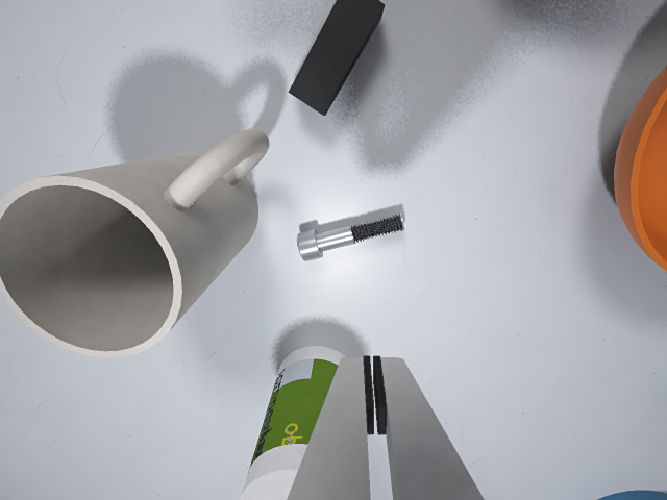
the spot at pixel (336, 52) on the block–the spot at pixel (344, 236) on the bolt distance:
97 mm.
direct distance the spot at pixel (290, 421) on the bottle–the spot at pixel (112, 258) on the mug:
126 mm.
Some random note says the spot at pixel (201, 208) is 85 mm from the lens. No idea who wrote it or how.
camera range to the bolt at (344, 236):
210 mm.
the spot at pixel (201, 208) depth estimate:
148 mm.
